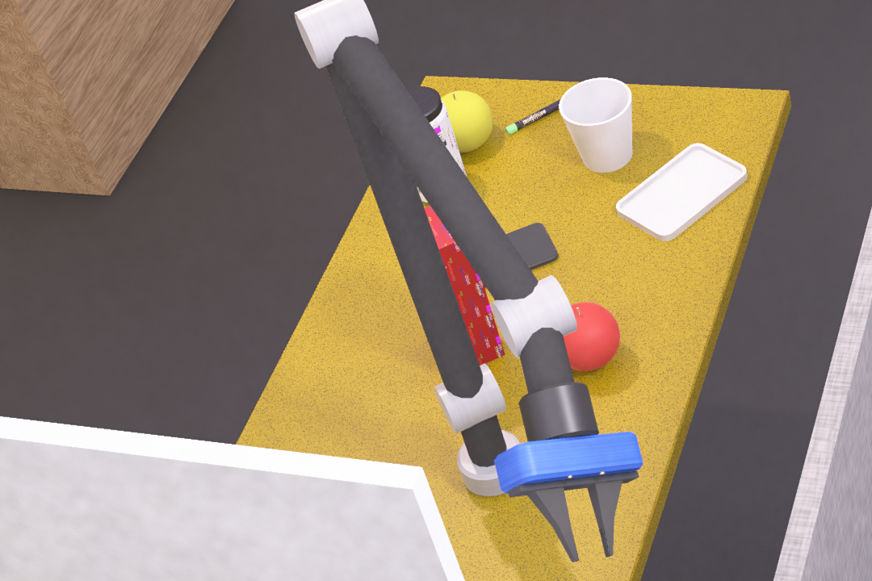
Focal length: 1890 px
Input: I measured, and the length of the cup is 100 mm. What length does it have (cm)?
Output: 10 cm
